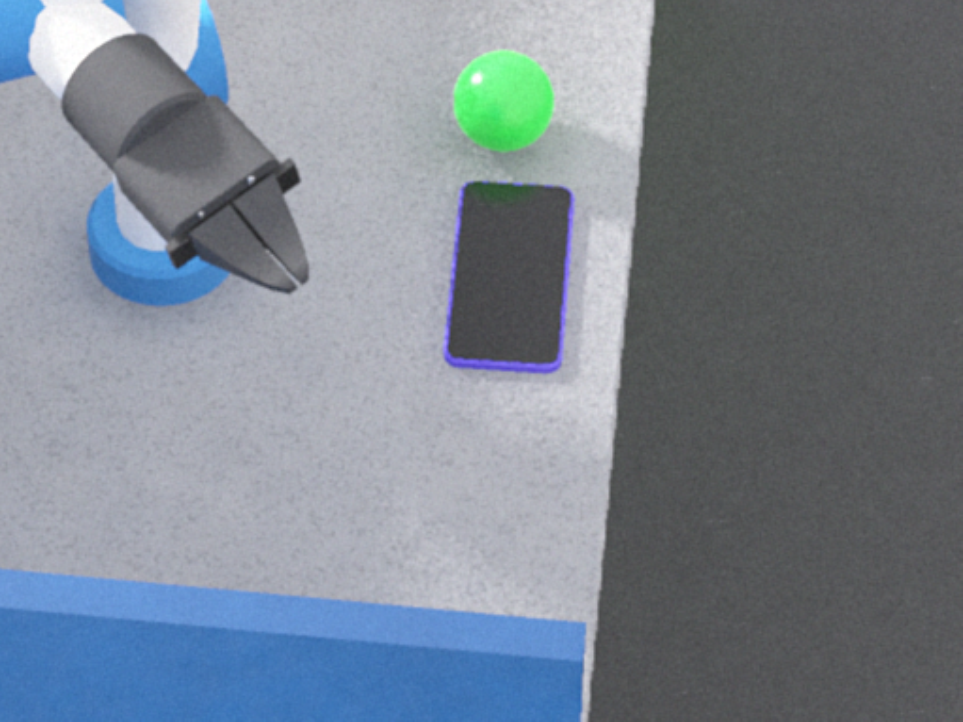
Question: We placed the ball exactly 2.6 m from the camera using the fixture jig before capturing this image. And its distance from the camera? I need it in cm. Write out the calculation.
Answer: Depth ≈ 260.0 cm, as given
There's nothing to calculate: the depth is 260.0 cm.
